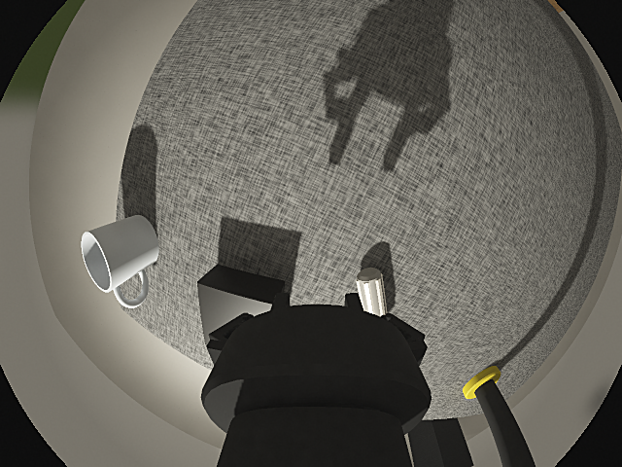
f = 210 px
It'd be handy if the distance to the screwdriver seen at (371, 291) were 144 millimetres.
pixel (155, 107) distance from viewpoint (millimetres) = 171
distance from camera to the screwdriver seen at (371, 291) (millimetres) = 184
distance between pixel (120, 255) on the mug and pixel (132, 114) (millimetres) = 1200
